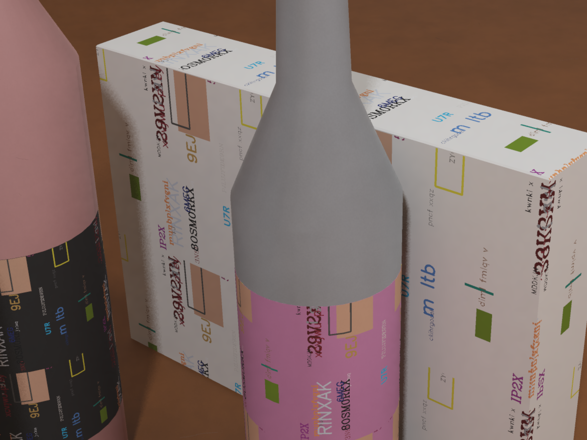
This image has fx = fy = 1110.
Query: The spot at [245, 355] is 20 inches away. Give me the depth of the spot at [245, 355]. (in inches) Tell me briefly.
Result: The depth is 20 inches.
